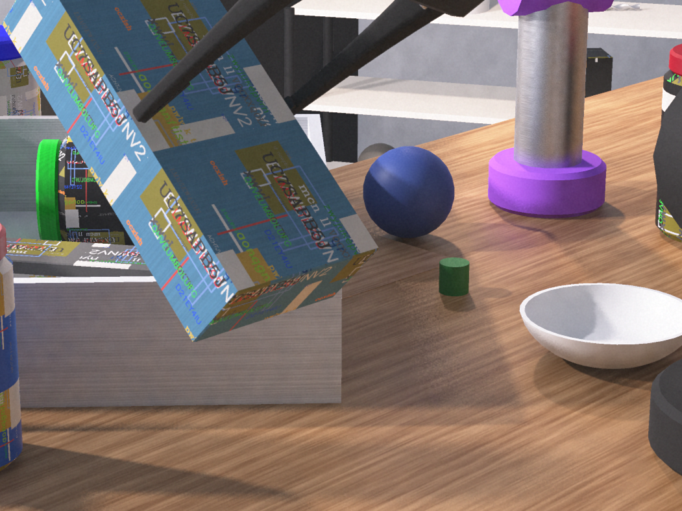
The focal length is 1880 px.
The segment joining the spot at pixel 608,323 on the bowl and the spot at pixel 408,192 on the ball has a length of 21.1 cm.
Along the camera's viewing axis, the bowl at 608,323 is 118.3 cm out.
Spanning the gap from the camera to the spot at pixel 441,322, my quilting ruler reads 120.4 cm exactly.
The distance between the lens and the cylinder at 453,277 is 124.7 cm.
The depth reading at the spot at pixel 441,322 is 120.4 cm.
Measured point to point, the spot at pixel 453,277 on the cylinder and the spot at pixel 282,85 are 166 cm apart.
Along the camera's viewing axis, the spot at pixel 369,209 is 135.3 cm out.
